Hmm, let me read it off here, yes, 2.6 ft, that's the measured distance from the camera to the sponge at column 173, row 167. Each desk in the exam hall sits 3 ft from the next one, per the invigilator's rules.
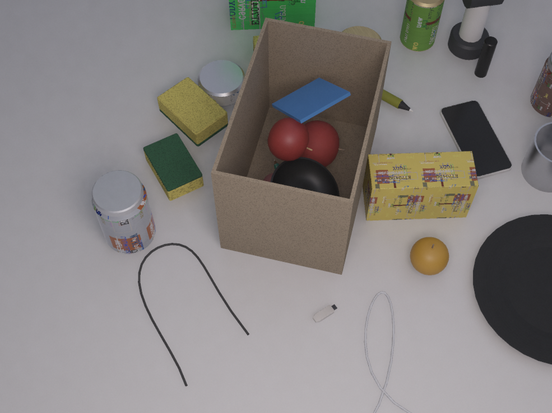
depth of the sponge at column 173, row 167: 2.6 ft
